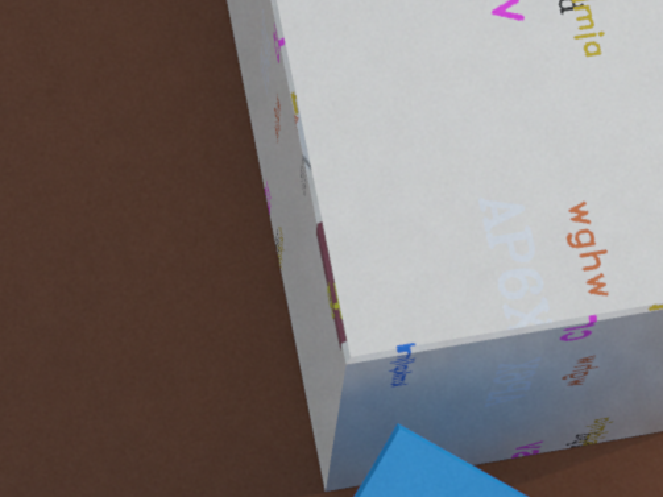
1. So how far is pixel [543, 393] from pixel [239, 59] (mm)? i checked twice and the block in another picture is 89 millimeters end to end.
100 millimeters.
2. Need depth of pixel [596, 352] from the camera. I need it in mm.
406 millimeters.
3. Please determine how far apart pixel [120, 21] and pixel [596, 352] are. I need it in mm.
129 millimeters.
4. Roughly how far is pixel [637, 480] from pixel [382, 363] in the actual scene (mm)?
88 millimeters.
